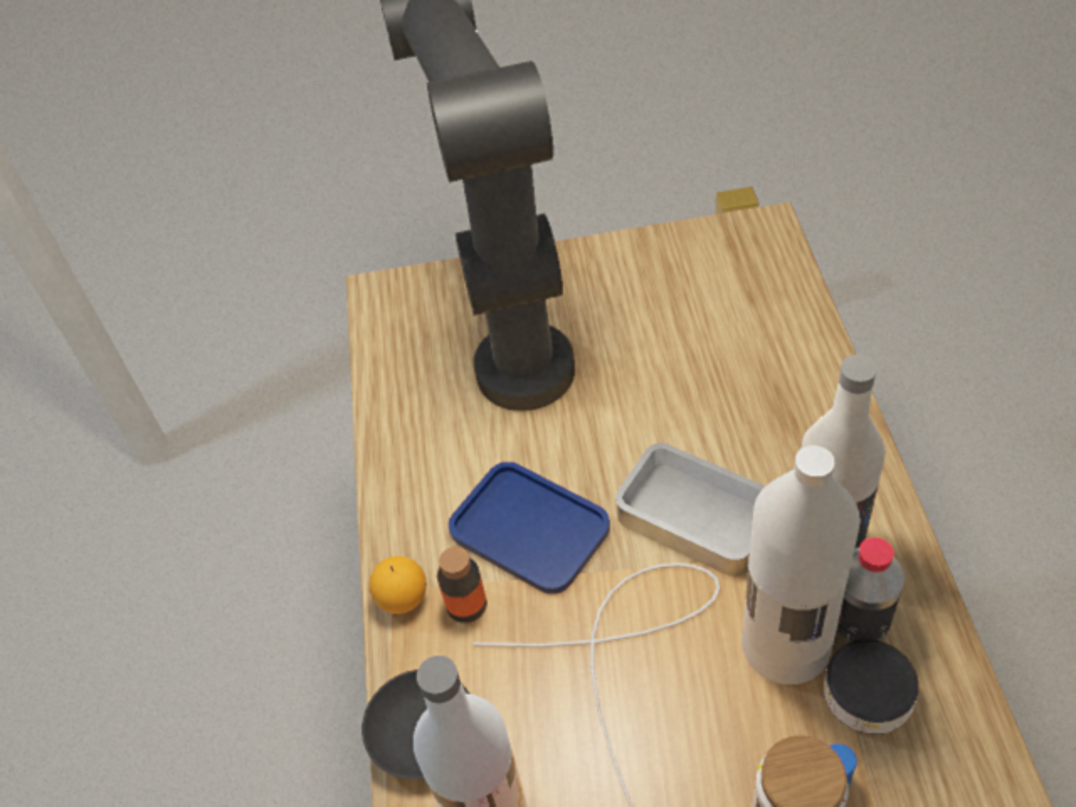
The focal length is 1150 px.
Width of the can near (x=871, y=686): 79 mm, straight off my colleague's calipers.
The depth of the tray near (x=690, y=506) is 1193 mm.
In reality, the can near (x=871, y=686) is 79 mm wide.
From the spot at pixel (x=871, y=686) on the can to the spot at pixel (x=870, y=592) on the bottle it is 87 mm.
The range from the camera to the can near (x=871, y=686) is 1020 mm.
